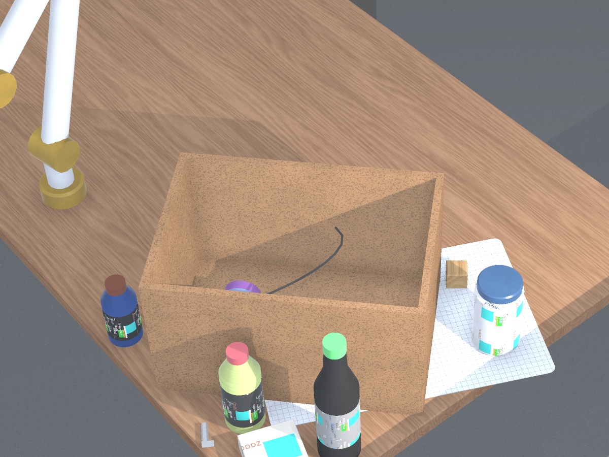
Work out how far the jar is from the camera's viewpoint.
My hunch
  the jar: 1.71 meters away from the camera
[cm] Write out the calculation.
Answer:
True size ~ 6.8 cm
Edges: (473, 308), (522, 312)
Apparent size = sqrt((522 - 473)**2 + (312 - 308)**2) = 49 px
Focal length ~ 1450 px
Distance from the camera = focal length * true size / apparent size = 1450 * 6.8 / 49 = 201.2 cm
